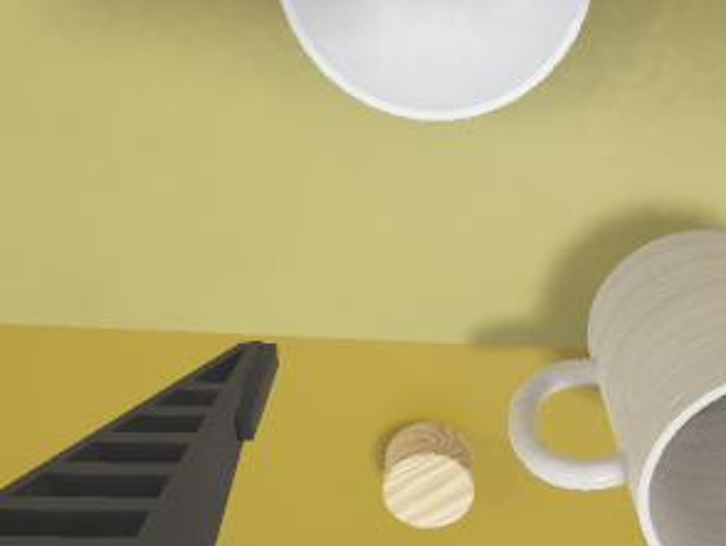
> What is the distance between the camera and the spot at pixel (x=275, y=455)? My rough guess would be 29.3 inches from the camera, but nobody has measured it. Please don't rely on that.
about 15.5 inches
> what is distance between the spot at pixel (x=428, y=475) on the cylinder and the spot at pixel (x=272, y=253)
about 4.4 inches
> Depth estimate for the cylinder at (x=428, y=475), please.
about 14.3 inches
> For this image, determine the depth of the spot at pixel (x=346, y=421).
about 15.1 inches
